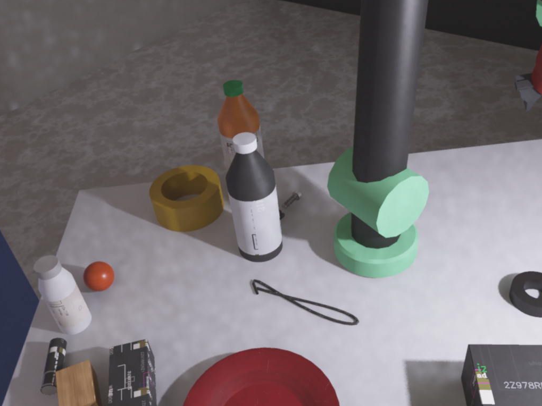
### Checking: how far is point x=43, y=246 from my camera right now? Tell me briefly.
I'd say 2044 millimeters.

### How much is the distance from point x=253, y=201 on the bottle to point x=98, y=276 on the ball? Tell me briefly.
Straight line: 242 millimeters.

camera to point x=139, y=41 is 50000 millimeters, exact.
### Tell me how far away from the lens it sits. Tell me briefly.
That 50000 millimeters doesn't fit this picture. I'd estimate 3379 millimeters.

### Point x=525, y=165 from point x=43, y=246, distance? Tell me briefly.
The distance is about 1714 millimeters.

